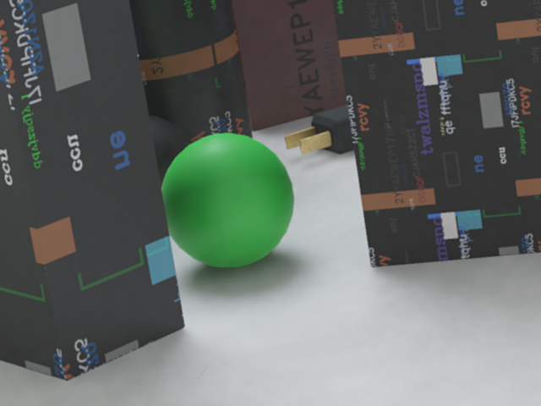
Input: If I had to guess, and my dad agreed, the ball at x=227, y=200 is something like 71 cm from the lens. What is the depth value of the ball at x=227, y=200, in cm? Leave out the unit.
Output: 83.4
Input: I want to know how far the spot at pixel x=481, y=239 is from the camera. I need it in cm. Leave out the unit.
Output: 82.9
